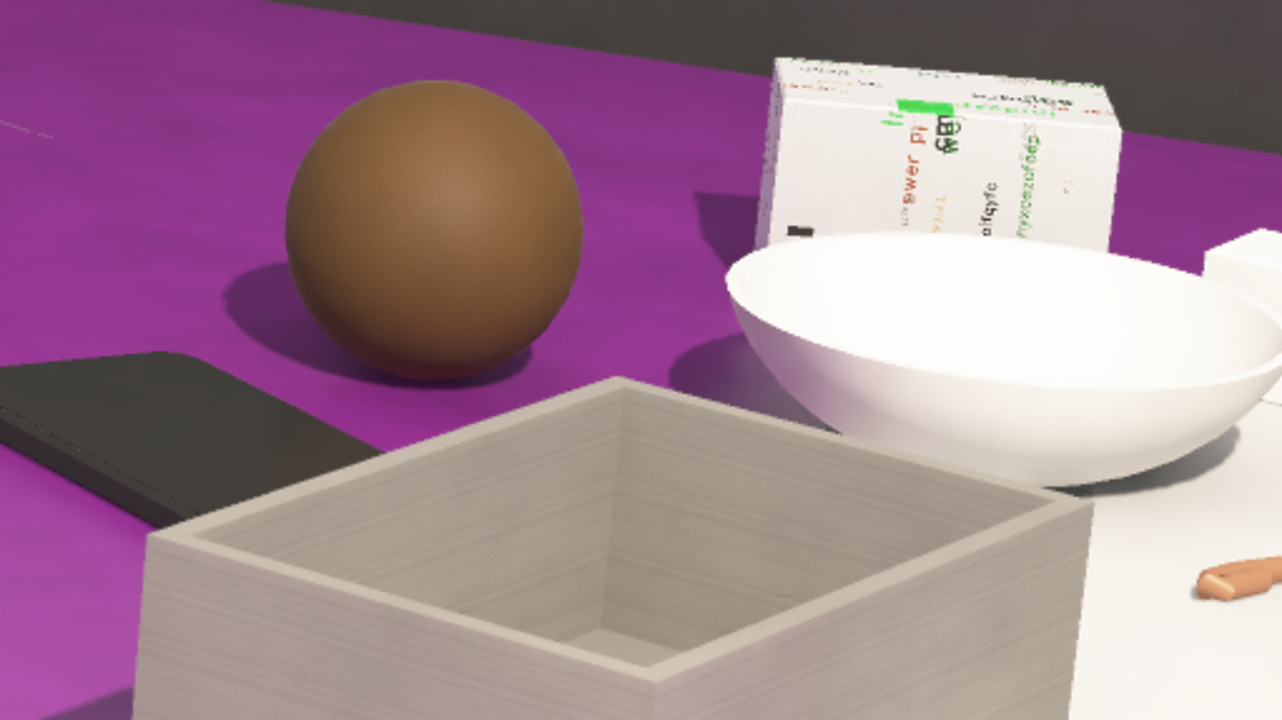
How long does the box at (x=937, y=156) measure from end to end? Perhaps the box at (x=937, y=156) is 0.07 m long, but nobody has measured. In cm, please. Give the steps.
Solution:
Distance from the camera ≈ 168.3 cm
Edges: (765, 153), (1115, 183)
Size in pixels = sqrt((1115 - 765)^2 + (183 - 153)^2) = 351 px
Focal length ≈ 6590 px
Real size = distance from the camera * size in pixels / focal length = 168.3 * 351 / 6590 = 9.0 cm
